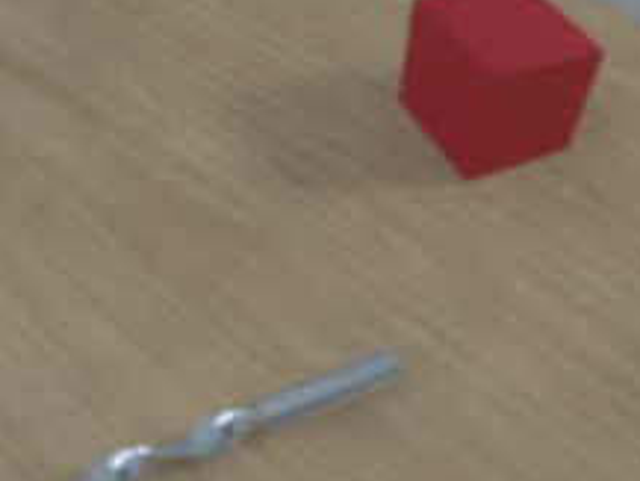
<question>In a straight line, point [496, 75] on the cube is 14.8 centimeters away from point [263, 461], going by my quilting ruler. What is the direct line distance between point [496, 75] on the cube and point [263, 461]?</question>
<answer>14.8 centimeters</answer>
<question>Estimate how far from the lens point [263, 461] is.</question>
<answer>20.1 centimeters</answer>
